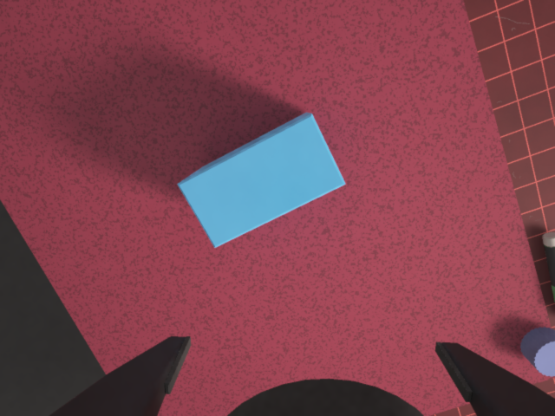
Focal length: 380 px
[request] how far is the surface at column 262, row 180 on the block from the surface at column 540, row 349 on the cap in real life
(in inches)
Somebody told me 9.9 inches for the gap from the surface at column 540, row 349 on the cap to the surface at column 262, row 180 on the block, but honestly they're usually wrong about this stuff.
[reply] approx. 11.7 inches
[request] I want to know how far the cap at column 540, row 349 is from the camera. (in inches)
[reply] approx. 13.3 inches
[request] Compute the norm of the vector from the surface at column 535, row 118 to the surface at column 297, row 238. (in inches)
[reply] approx. 8.6 inches
